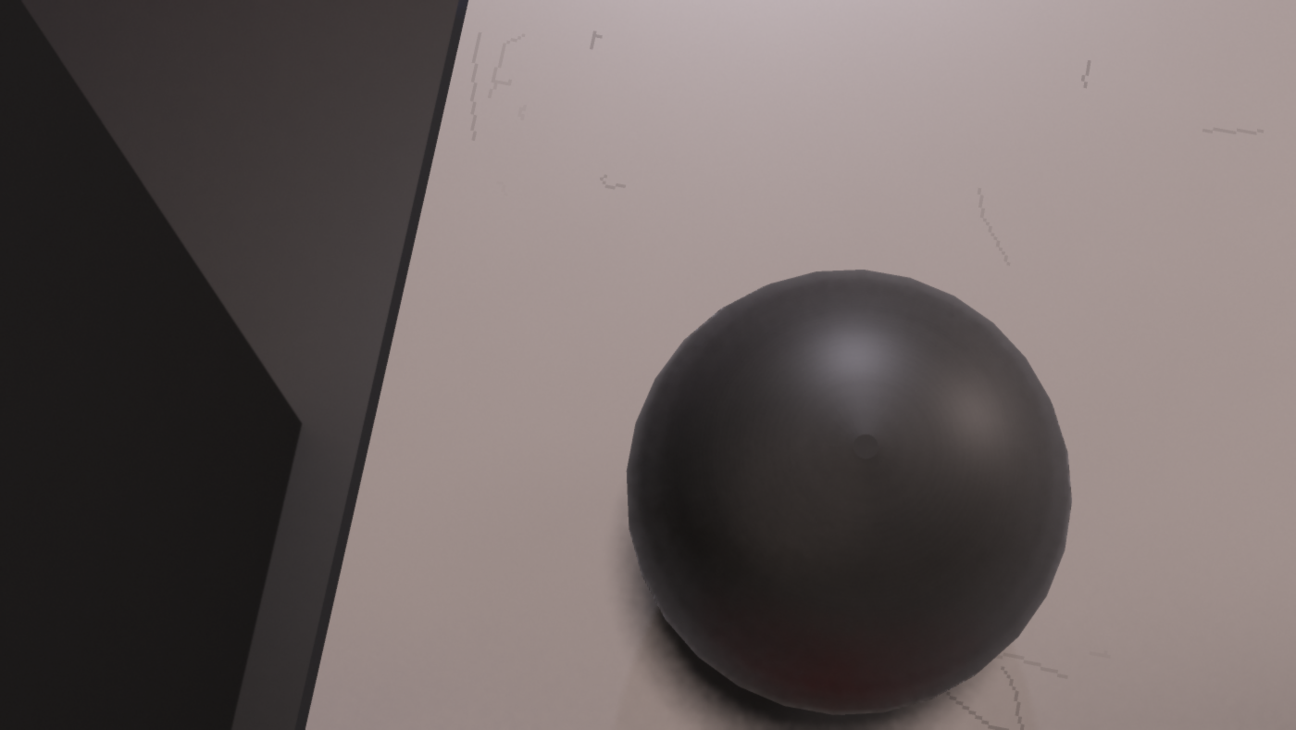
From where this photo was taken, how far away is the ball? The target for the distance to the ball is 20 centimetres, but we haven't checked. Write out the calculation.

True span ≈ 6.4 cm
Edge pixels: (654, 596), (1042, 387)
Apparent span = √((1042 − 654)² + (596 − 387)²) = 441 px
Focal length ≈ 2450 px
Distance from the camera = focal length × true span / apparent span = 2450 × 6.4 / 441 = 35.6 cm
